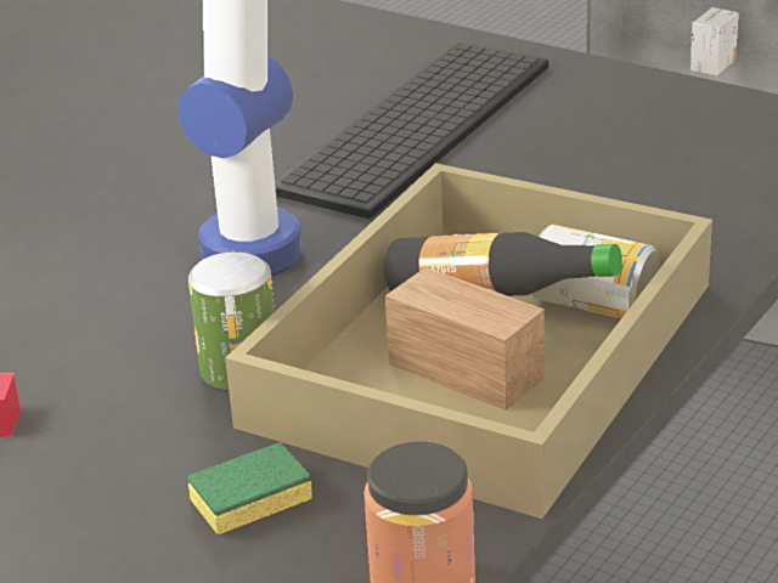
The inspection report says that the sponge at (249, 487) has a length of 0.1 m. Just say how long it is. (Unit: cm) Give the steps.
True size = 10.0 cm, as given
No estimate is needed, so the answer is 10.0 cm.
